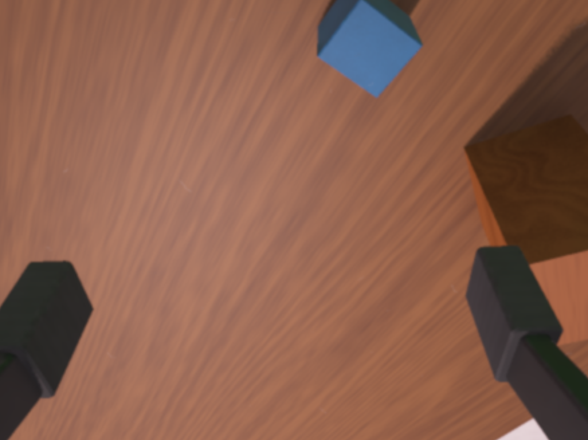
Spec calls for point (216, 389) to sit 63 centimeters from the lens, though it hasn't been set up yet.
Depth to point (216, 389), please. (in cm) 44.1 centimetres
